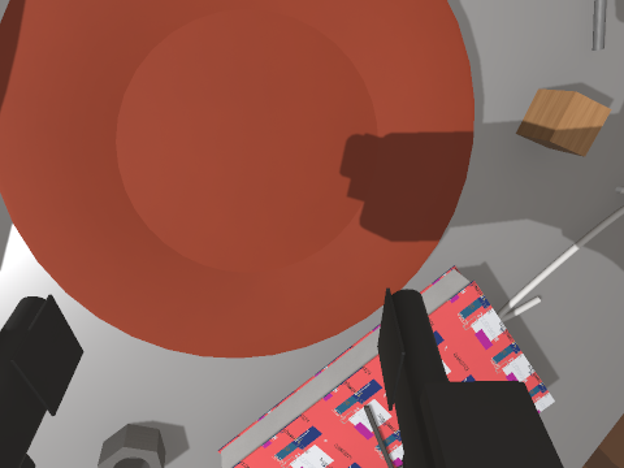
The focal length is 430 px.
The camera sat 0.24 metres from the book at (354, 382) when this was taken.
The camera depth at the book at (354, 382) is 0.24 metres.
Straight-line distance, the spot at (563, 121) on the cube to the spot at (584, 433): 0.266 metres.
